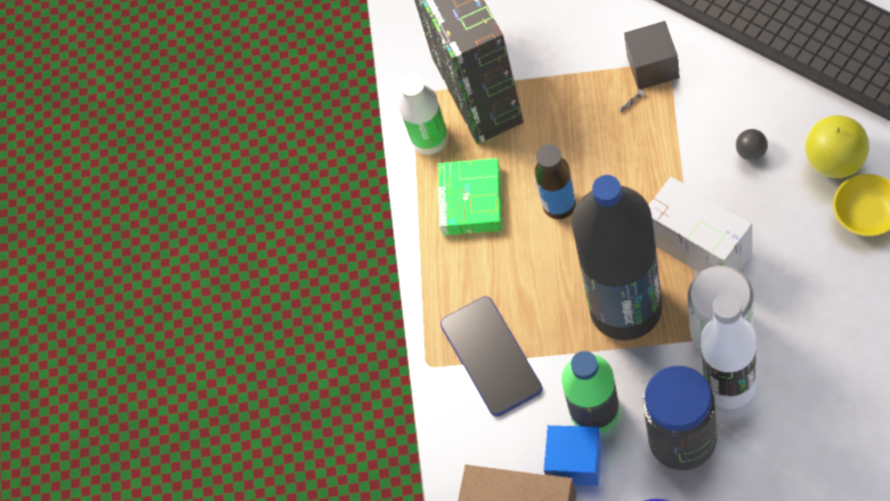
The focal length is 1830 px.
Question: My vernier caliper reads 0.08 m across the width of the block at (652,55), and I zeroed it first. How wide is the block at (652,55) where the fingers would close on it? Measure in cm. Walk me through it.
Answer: Physical span ≈ 8.0 cm (your figure)
Answer: 8.0 cm
